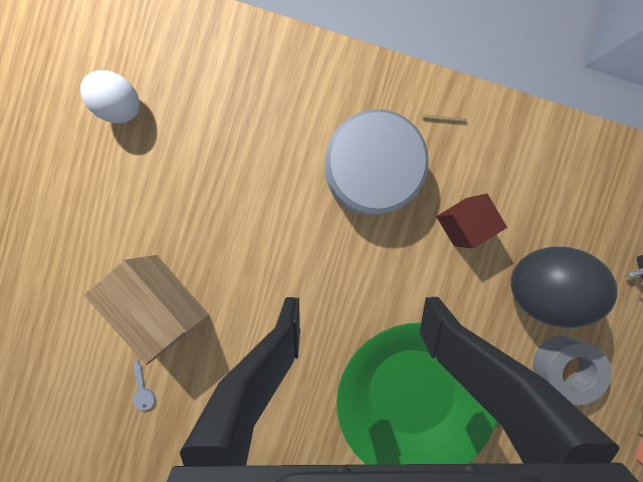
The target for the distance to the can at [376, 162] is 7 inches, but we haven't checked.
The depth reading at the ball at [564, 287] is 8 inches.
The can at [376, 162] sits 9 inches from the camera.
